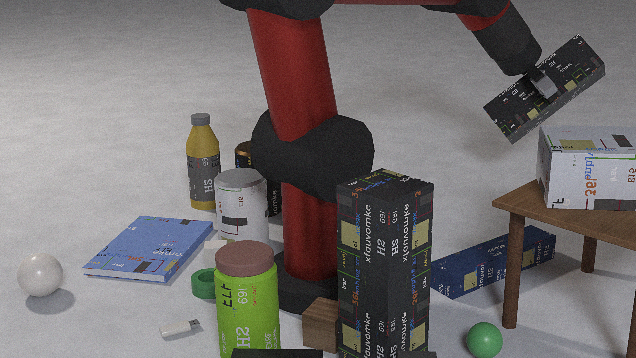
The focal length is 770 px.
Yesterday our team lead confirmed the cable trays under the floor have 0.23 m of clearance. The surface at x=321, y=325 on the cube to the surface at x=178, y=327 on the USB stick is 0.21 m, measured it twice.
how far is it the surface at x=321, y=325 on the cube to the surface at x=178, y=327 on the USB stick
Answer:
0.21 m.
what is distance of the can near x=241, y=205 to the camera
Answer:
1.285 m.
